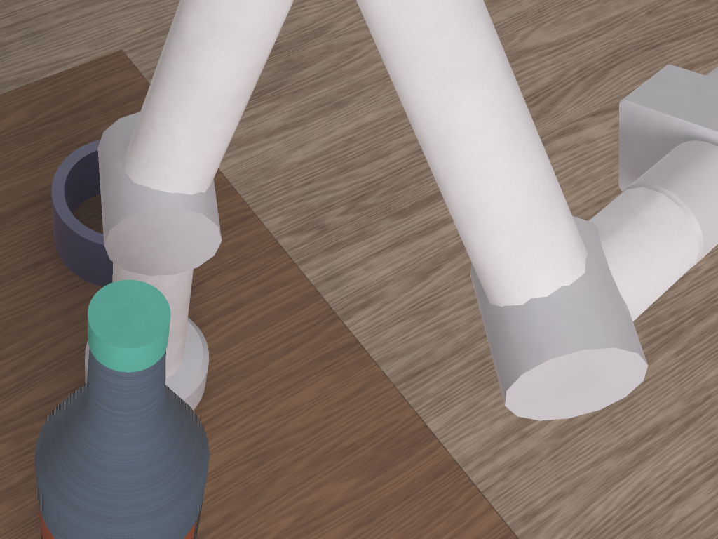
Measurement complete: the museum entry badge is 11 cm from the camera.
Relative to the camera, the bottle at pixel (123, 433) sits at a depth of 48.5 cm.
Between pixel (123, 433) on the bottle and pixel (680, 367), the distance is 150.2 cm.
